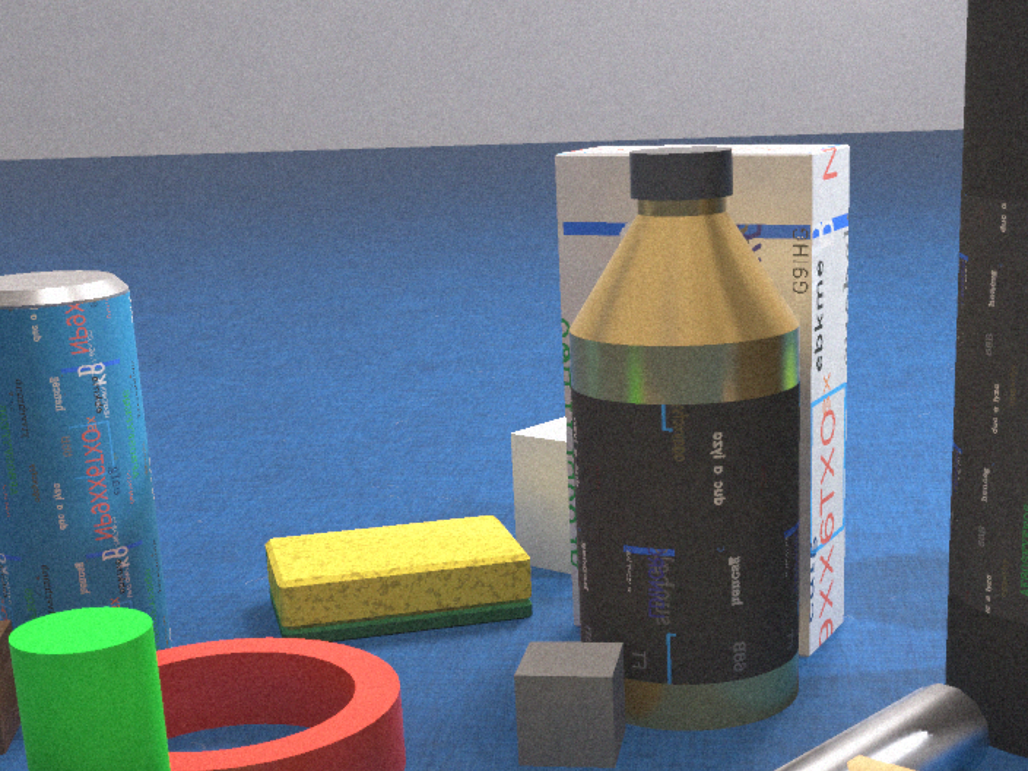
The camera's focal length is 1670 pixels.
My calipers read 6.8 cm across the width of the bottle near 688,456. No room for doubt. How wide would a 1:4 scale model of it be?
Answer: 1.7 cm
